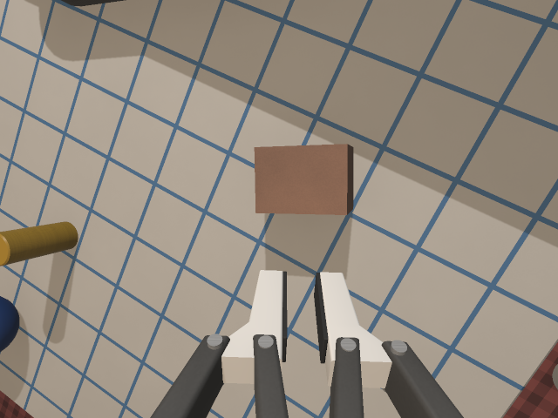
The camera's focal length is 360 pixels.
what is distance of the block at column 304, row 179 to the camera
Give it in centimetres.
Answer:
21.5
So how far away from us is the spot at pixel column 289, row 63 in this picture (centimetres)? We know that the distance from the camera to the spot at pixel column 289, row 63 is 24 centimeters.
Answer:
24
